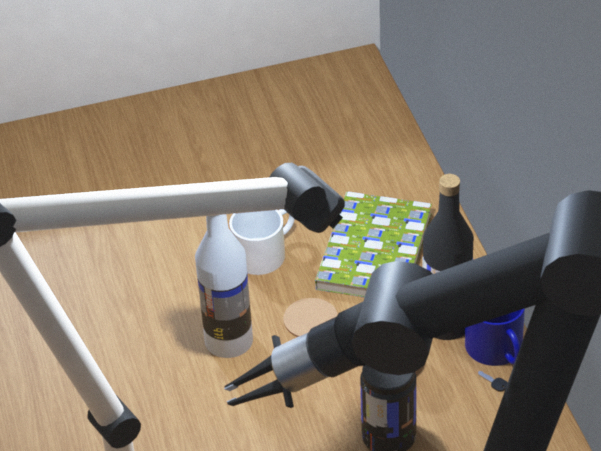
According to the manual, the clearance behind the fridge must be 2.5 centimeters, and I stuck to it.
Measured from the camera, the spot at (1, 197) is 306 centimeters away.
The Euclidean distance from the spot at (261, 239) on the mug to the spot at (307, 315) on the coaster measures 14 centimeters.
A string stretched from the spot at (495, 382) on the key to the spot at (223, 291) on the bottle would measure 44 centimeters.
